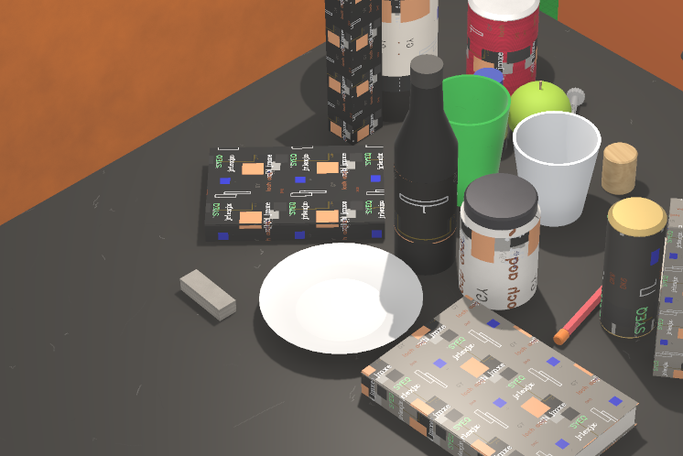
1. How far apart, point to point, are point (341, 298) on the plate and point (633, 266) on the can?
29cm.
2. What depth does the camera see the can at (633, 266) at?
199cm.
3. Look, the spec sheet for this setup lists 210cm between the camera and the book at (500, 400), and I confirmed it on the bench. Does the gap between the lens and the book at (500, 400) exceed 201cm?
Yep.
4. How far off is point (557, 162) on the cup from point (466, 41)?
28cm.
